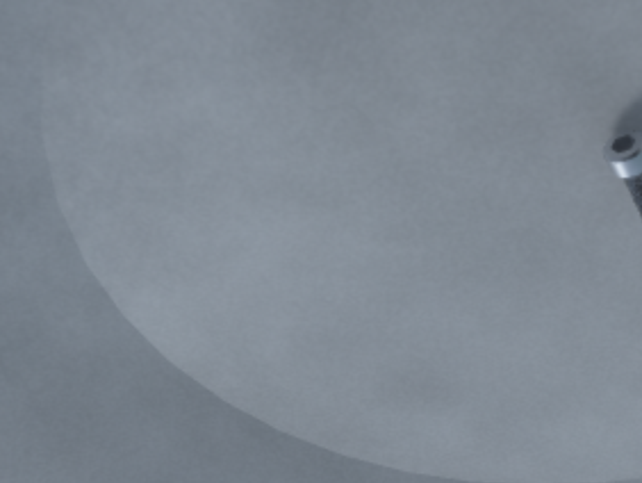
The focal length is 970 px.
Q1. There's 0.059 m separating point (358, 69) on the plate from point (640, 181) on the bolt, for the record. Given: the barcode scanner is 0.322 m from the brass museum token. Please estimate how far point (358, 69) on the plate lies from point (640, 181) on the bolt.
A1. 0.059 m.

